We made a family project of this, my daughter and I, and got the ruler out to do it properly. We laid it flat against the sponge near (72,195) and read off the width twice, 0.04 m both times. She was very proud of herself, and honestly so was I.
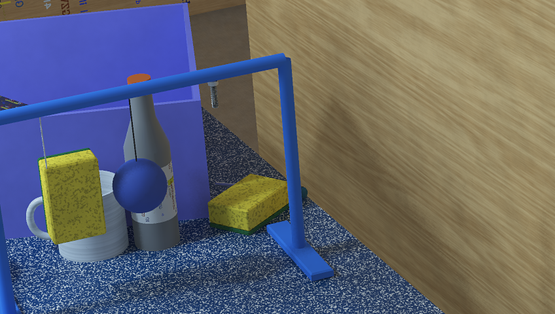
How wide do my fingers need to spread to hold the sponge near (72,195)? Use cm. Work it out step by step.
True span ≈ 4.0 cm (as stated)
Answer: 4.0 cm
